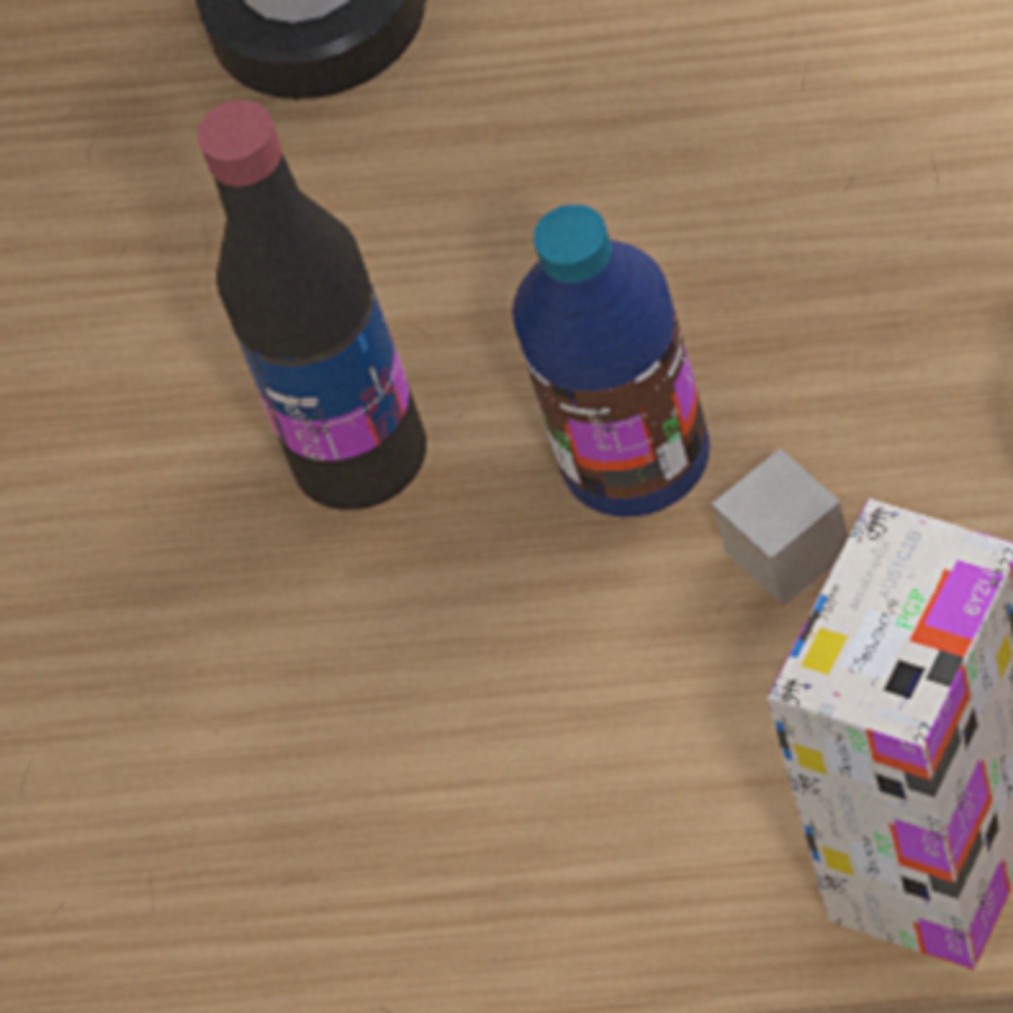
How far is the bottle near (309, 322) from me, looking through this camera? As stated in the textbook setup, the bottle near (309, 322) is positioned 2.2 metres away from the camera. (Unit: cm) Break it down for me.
Distance ≈ 220.0 cm (from the question)
No estimate is needed, so the answer is 220.0 cm.
